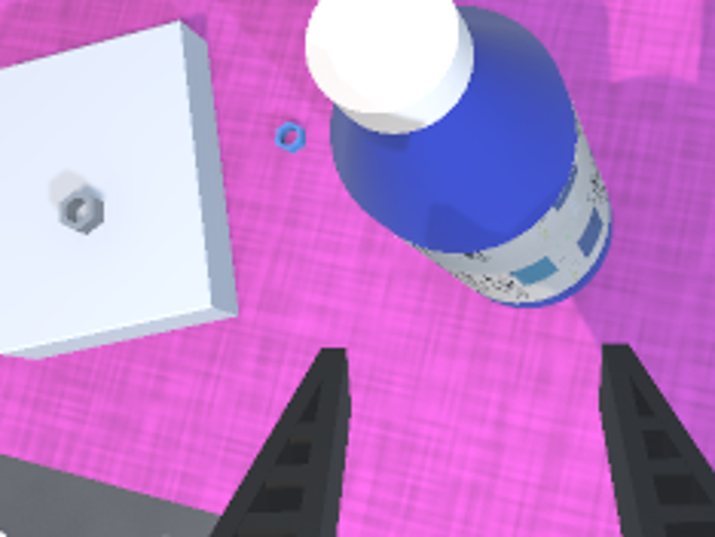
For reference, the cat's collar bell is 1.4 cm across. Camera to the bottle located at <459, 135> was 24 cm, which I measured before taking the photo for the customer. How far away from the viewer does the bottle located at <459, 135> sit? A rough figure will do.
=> 24 cm
